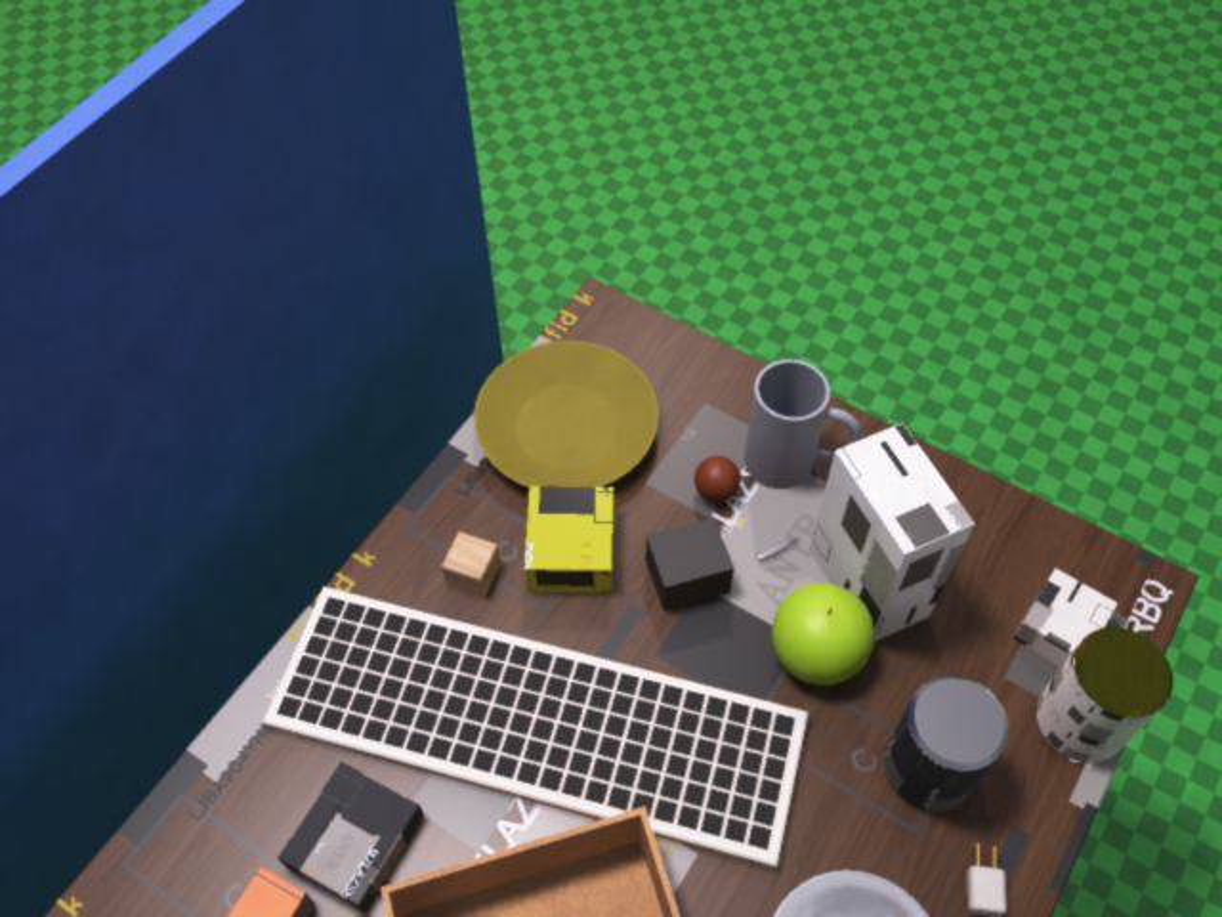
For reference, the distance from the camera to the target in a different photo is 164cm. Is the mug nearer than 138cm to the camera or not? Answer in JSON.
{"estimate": true}
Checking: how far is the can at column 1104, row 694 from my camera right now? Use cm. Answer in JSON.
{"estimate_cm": 92}
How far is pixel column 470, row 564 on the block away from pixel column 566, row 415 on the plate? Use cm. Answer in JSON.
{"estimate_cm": 20}
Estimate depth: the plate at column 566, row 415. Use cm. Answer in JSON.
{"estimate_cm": 119}
